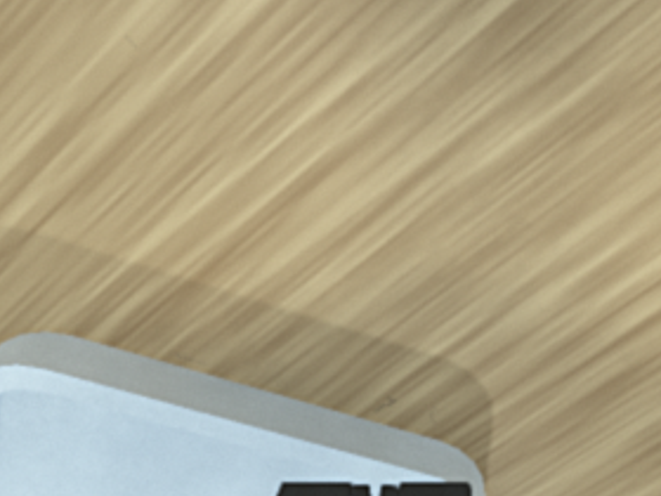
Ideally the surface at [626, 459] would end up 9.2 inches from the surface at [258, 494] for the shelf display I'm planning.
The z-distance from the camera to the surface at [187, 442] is 7.5 inches.
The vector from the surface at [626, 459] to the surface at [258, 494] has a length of 3.7 inches.
